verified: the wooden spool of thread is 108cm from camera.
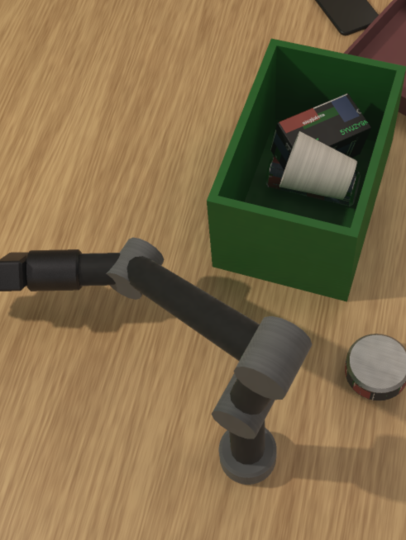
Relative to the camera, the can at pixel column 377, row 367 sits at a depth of 123cm.
